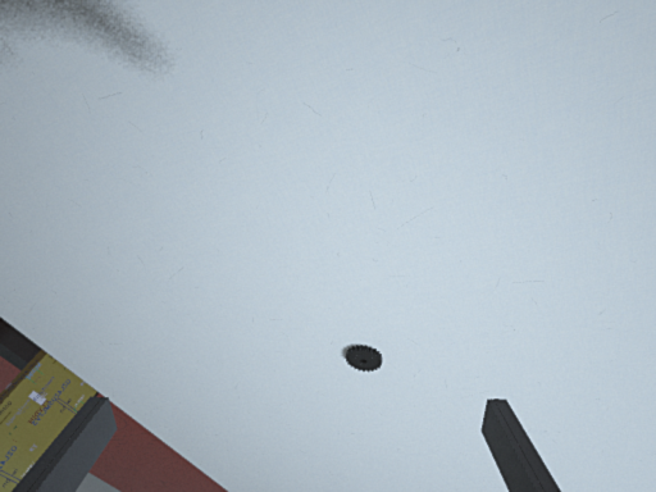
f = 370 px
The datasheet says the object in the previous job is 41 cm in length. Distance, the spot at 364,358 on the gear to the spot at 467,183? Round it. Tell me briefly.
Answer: That's roughly 29 cm.
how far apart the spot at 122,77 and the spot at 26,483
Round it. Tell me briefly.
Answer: Somewhere around 34 cm.
